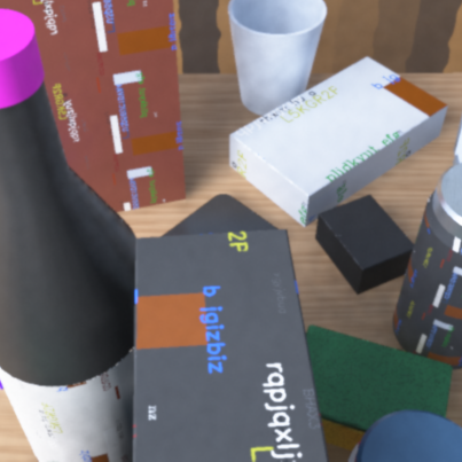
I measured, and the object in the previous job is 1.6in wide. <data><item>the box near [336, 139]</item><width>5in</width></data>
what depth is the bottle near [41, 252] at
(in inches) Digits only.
13.4
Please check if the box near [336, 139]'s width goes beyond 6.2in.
No
